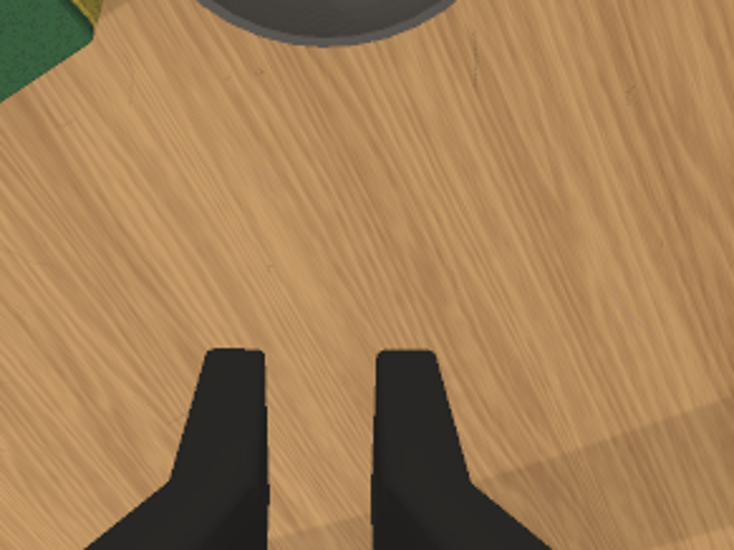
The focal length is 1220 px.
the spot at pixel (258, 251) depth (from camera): 0.422 metres
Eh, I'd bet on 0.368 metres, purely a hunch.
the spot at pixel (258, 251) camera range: 0.422 metres
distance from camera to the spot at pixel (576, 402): 0.475 metres
